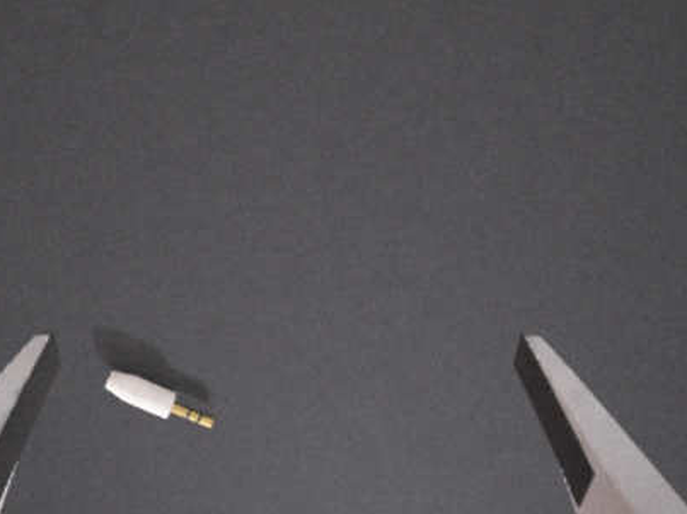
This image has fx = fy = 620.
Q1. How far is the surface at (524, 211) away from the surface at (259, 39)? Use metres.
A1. 0.081 m

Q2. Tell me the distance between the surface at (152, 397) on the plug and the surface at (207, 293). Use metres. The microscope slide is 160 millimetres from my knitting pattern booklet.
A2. 0.036 m

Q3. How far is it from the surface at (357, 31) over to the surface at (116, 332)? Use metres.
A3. 0.105 m

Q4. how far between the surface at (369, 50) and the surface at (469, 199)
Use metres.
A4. 0.047 m

